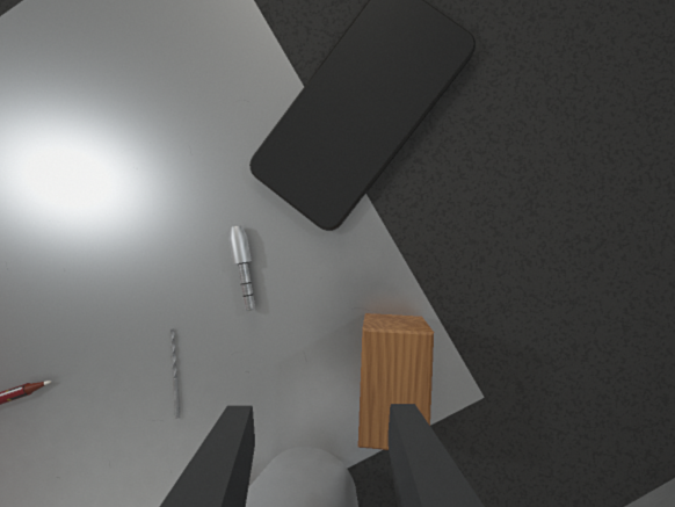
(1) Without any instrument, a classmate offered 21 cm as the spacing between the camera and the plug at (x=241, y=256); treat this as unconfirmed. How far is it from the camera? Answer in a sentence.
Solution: The depth is 24.4 cm.
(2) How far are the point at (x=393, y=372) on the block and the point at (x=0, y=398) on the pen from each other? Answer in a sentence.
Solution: They're about 26.2 cm apart.
